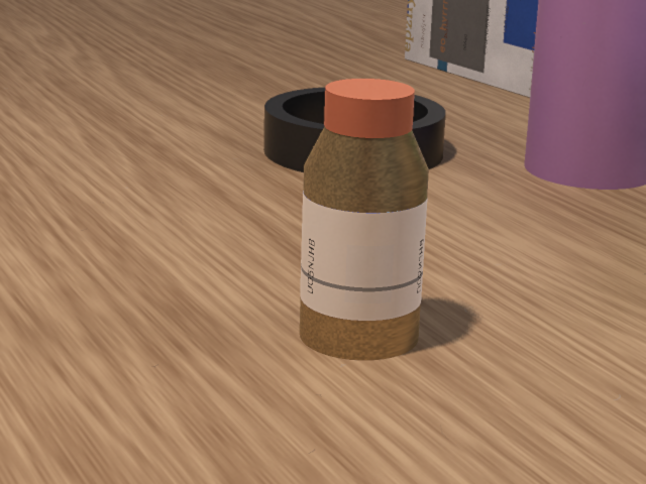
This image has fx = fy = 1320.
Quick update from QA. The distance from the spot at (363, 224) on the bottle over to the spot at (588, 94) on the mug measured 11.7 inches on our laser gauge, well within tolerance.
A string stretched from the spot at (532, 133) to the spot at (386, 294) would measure 12.1 inches.
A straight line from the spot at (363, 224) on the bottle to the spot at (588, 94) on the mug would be 11.7 inches long.
